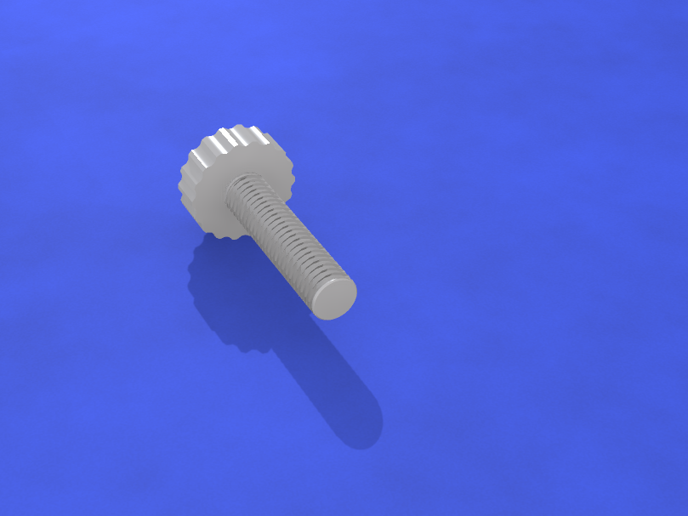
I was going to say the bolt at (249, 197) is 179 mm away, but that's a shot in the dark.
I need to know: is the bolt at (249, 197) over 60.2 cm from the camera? No.
